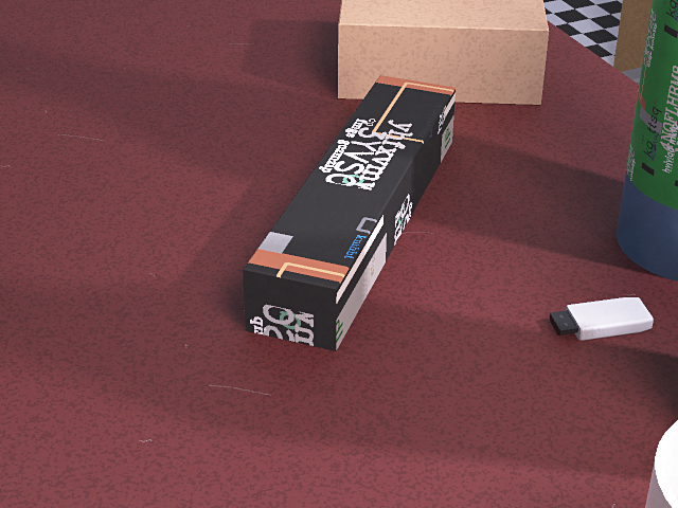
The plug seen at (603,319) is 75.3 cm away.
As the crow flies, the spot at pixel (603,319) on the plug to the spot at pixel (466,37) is 28.8 cm.
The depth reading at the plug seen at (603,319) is 75.3 cm.
